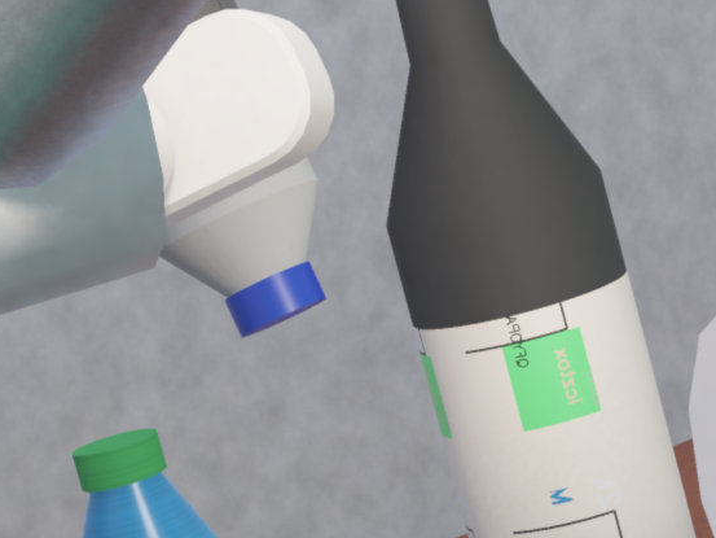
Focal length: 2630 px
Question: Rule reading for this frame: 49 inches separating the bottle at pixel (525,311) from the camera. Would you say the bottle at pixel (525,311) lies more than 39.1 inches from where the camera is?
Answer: yes

